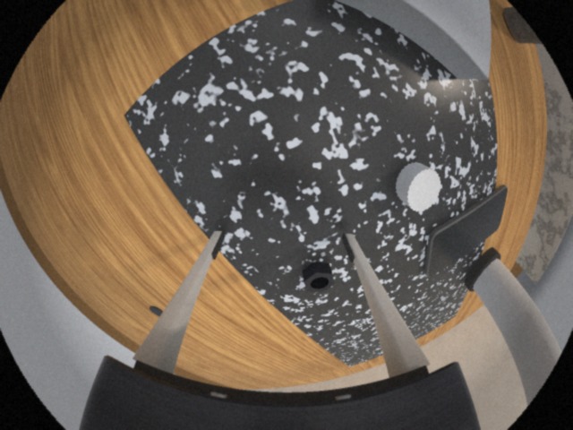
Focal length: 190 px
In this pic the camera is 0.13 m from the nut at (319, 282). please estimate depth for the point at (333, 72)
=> The camera is 0.07 m from the point at (333, 72).
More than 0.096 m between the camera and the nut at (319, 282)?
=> Yes
